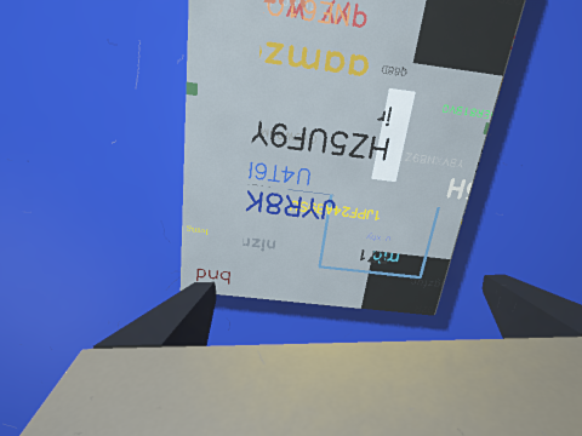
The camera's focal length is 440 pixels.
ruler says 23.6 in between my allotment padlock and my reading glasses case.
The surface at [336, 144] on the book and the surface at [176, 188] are 3.2 in apart.
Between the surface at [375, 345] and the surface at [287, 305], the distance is 6.9 in.
